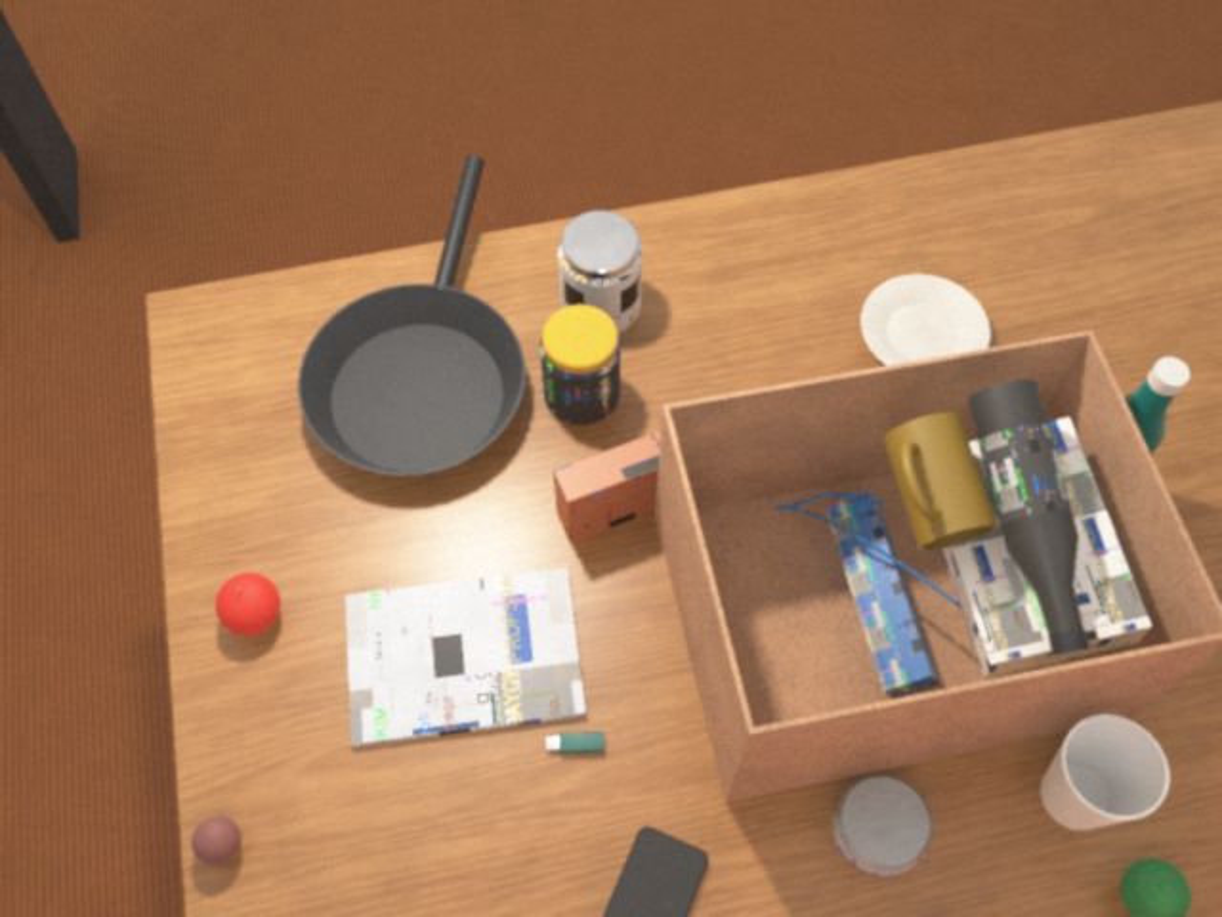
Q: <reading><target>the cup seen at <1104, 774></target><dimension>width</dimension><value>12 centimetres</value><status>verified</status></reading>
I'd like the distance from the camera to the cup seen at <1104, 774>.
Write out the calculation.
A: Physical size = 12.0 cm, as given
Edge pixels: (1041, 786), (1163, 755)
Size in the image = √((1163 - 1041)² + (786 - 755)²) = 126 px
Focal length ≈ 1240 px
Distance from the camera = focal length · physical size / size in the image = 1240 · 12.0 / 126 = 118.1 cm
